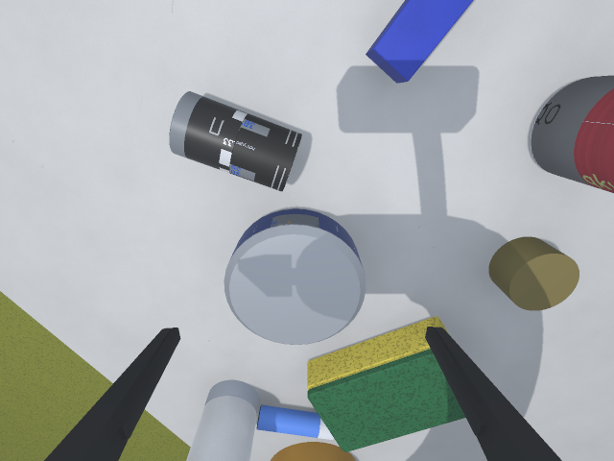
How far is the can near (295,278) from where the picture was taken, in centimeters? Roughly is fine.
18
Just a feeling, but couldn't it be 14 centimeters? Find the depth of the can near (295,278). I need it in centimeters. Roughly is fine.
18
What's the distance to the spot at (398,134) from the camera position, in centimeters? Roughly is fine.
18
